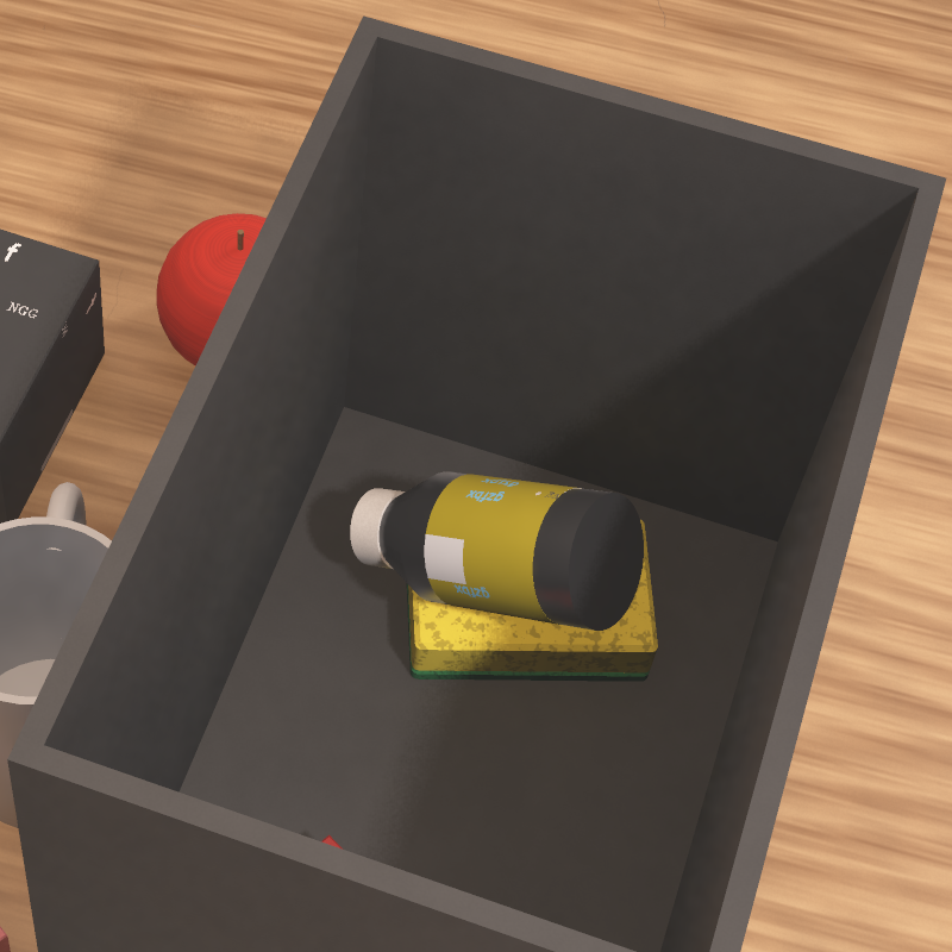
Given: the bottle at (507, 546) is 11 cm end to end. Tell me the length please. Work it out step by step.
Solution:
Physical size: about 11.0 cm (given)
Answer: 11.0 cm
